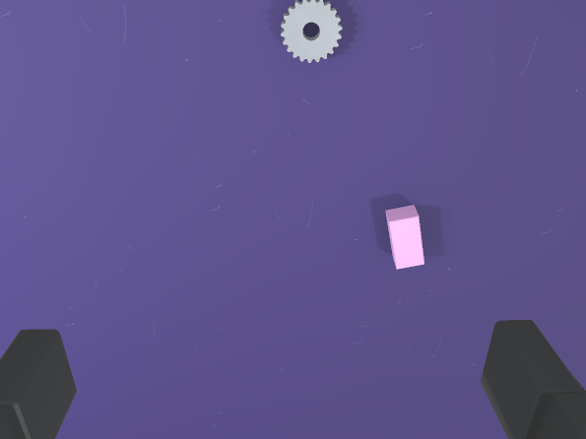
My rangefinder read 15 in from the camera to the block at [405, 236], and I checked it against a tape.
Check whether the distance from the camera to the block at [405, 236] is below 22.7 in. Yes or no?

Yes.

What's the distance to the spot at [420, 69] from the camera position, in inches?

13.2

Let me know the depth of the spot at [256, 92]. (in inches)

13.5

